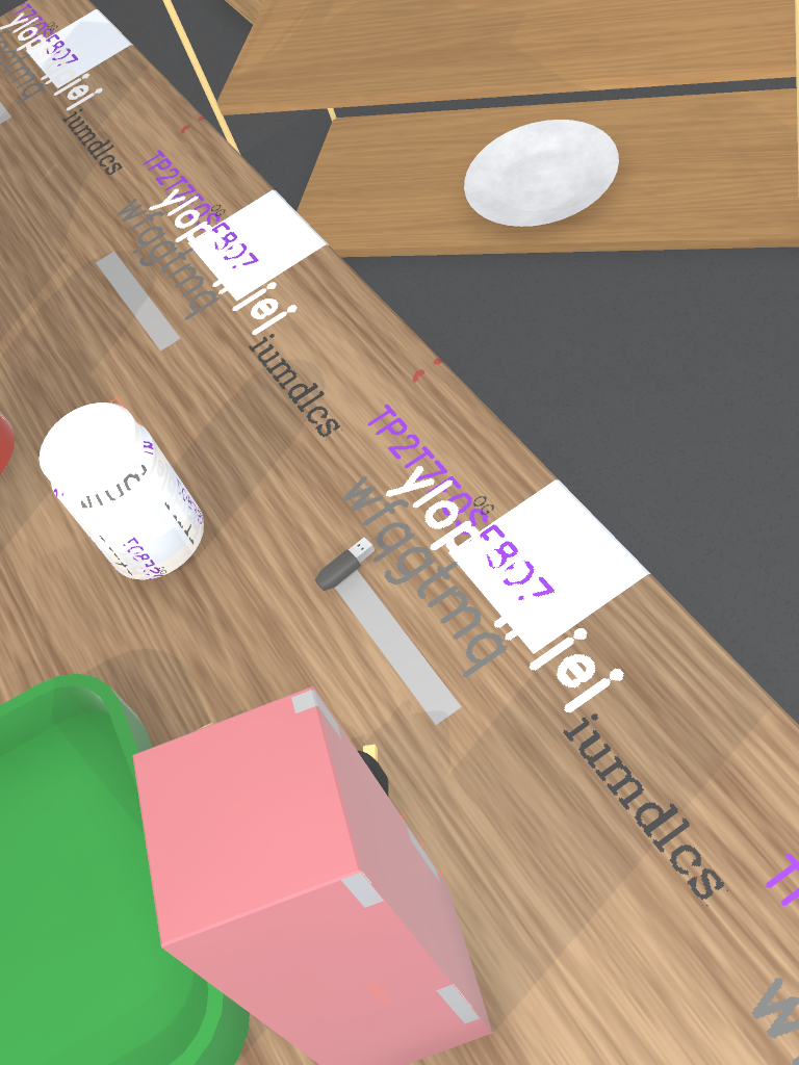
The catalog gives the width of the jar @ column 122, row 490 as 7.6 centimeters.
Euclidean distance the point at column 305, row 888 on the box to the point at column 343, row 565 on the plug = 41.1 centimeters.
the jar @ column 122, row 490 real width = 7.6 centimeters.
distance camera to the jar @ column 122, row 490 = 87 centimeters.
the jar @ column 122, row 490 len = 13.6 centimeters.
